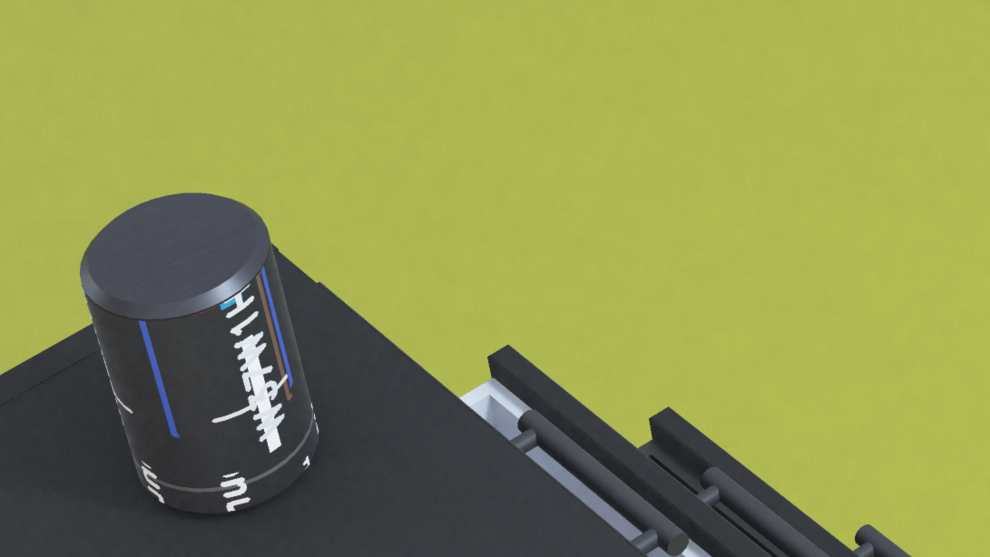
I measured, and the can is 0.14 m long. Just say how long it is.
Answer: Using the given value, 0.14 m.
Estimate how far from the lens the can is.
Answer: 1.5 m.
